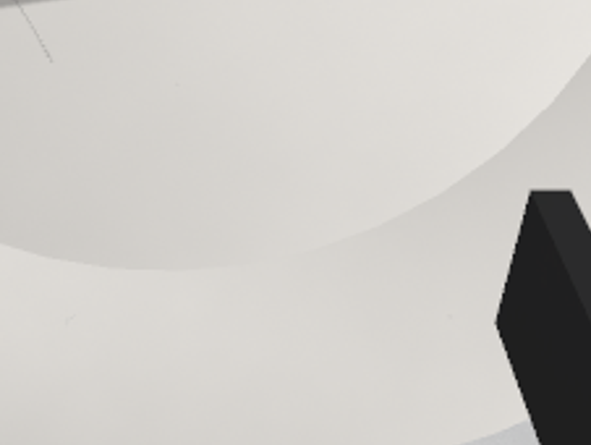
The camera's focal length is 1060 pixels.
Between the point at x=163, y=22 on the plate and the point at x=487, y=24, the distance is 5.3 cm.
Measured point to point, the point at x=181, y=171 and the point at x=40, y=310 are 4.1 cm apart.
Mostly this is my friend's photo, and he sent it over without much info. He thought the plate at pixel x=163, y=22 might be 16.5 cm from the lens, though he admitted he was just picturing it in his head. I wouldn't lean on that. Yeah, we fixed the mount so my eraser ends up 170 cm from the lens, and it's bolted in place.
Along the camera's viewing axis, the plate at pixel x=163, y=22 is 16.9 cm out.
